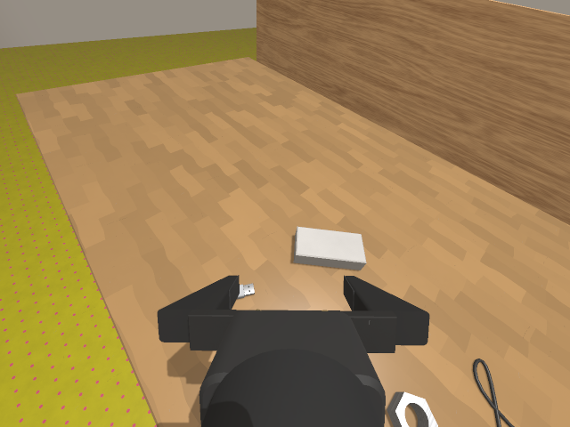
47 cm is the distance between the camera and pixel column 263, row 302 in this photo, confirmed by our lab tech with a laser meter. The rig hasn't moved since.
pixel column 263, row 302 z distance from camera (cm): 47
